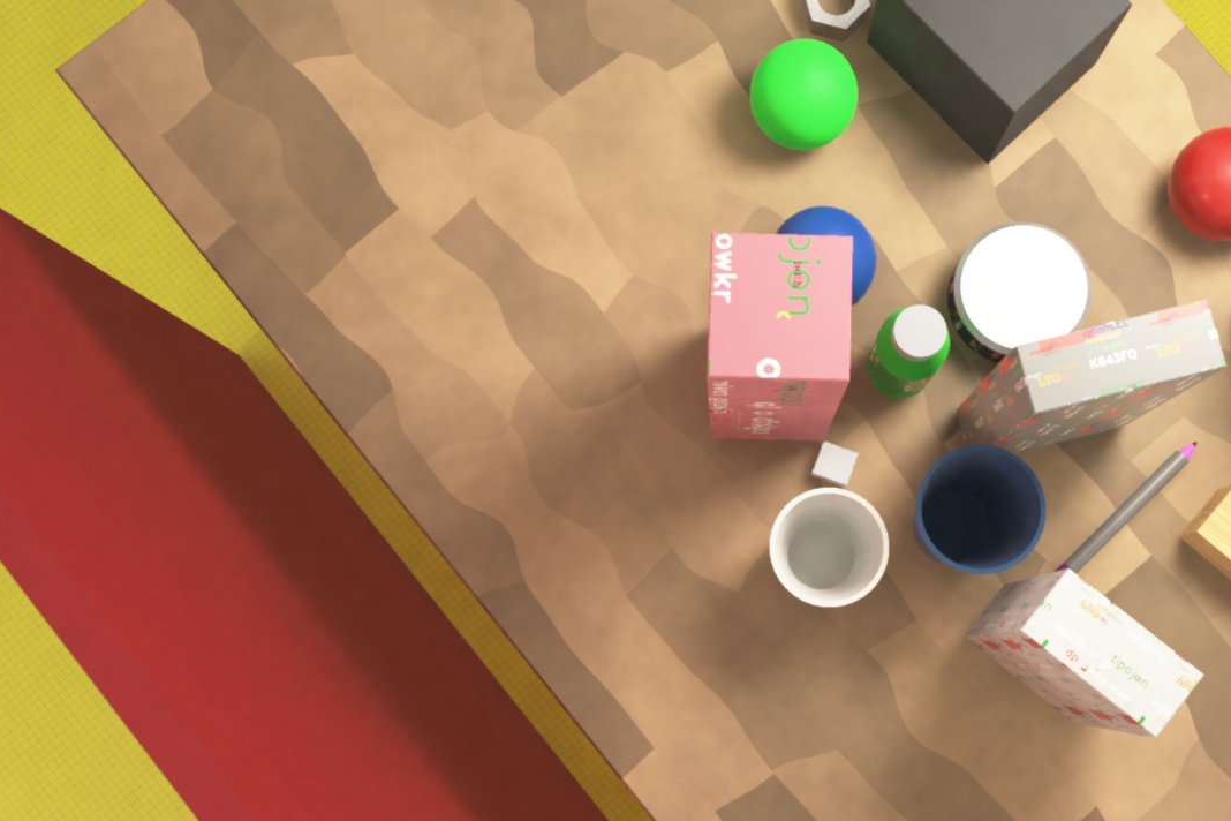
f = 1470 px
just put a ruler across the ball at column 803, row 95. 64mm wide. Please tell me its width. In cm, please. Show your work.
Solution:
Physical size ≈ 6.4 cm (your figure)
Answer: 6.4 cm
